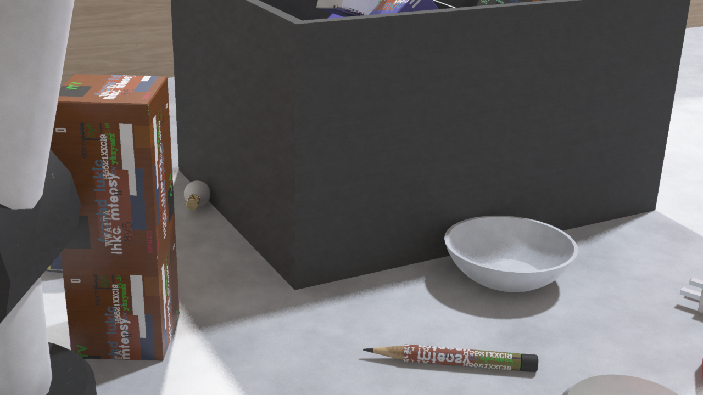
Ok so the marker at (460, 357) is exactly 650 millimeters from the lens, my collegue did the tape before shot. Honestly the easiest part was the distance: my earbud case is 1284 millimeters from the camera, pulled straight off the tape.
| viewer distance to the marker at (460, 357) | 650 millimeters. |
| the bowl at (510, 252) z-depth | 811 millimeters. |
